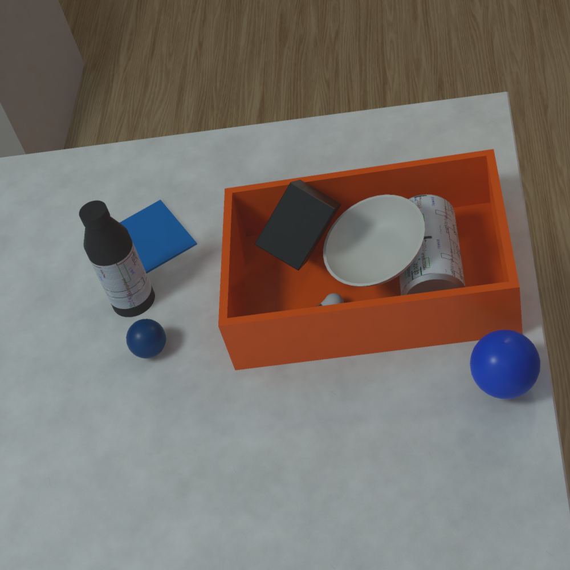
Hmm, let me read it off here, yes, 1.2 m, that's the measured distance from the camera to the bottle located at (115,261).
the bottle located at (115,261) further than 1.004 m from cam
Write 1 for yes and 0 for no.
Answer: 1
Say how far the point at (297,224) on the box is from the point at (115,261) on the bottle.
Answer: As the crow flies, the point at (297,224) on the box to the point at (115,261) on the bottle is 0.202 m.
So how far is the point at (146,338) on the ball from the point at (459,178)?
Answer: Measured point to point, the point at (146,338) on the ball and the point at (459,178) are 0.385 m apart.
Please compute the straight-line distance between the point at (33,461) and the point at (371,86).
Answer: Between the point at (33,461) and the point at (371,86), the distance is 1.858 m.
